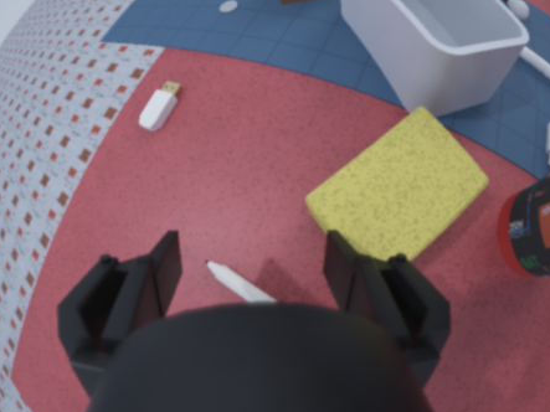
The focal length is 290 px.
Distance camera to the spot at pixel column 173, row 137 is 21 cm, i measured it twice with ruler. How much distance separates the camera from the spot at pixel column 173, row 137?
21 cm
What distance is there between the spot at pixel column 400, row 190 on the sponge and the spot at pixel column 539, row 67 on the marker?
20.7 cm
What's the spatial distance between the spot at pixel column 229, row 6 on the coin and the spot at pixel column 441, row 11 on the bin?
19.5 cm
